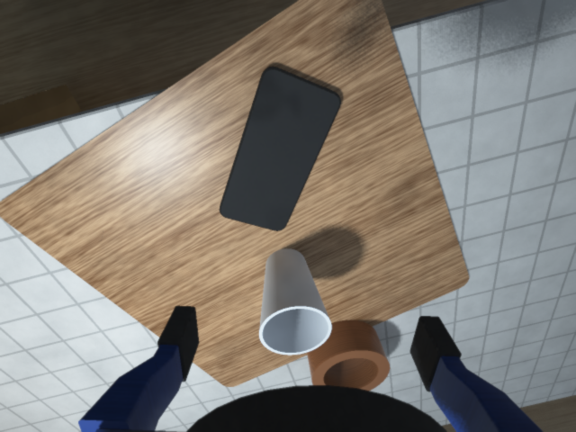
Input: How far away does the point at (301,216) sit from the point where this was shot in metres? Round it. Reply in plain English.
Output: 0.34 m, roughly.
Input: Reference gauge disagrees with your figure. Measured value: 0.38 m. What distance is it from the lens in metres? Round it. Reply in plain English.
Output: 0.38 m.
